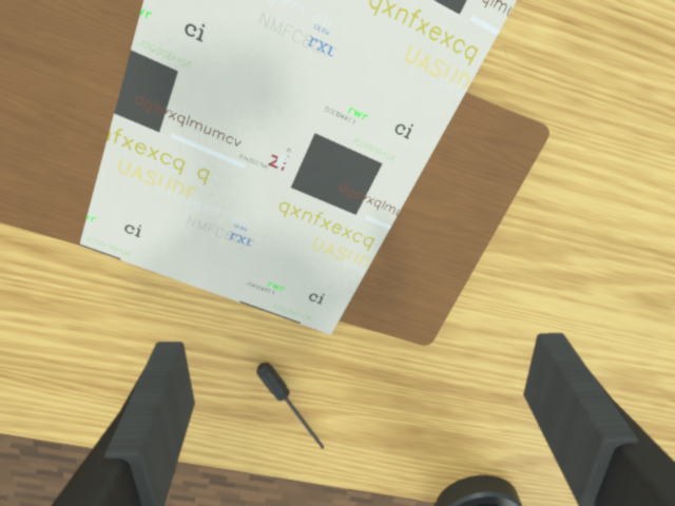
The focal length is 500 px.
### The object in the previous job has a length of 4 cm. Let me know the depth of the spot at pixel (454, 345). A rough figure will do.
The z-distance from the camera to the spot at pixel (454, 345) is 44 cm.

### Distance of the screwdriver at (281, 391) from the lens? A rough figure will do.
Seen from the camera, the screwdriver at (281, 391) lies at a depth of 44 cm.

